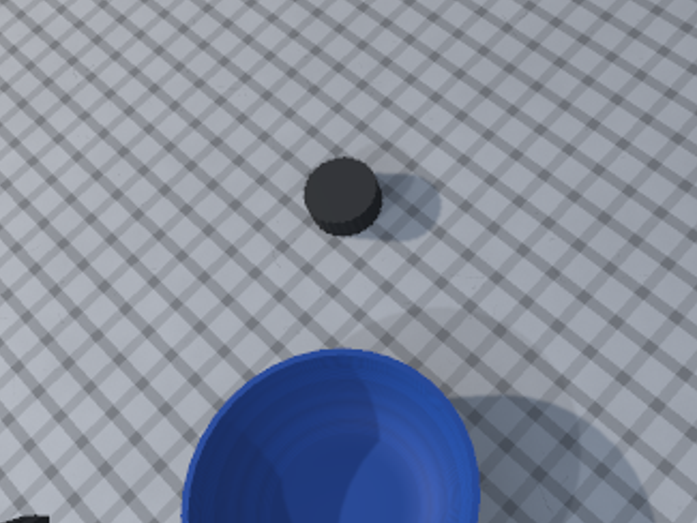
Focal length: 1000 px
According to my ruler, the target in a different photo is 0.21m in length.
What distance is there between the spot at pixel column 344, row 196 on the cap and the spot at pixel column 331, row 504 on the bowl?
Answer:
0.142m
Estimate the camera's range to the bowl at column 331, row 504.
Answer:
0.43m
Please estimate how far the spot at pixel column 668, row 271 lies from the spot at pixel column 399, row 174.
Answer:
0.137m
